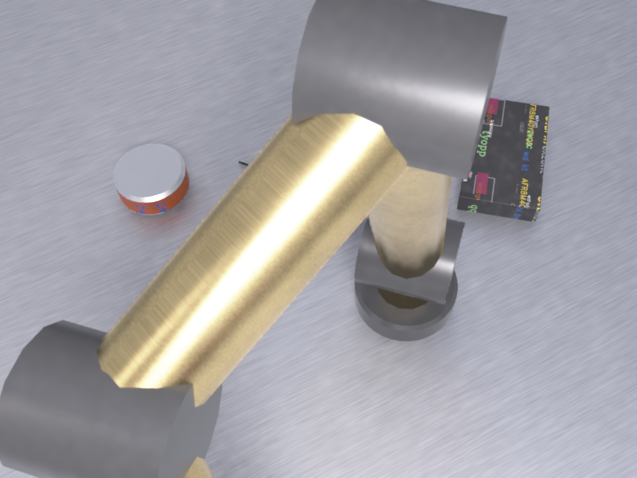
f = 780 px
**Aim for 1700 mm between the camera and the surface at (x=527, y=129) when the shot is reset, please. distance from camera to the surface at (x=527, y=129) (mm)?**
Around 939 mm.

